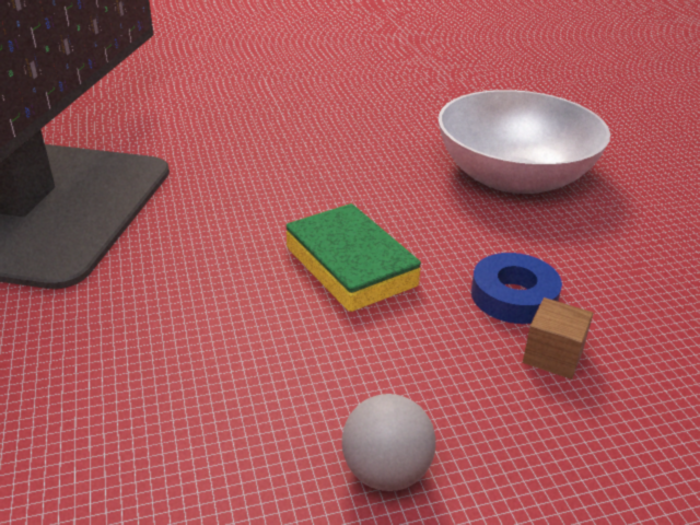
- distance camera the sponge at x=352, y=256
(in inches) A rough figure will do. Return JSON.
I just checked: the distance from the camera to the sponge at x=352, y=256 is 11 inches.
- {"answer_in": 11}
